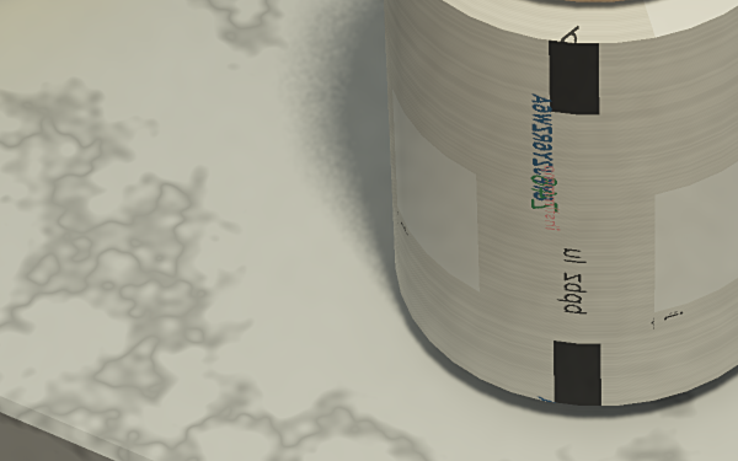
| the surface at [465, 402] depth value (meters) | 1.116 |
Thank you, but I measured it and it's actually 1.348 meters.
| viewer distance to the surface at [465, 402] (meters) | 1.348 |
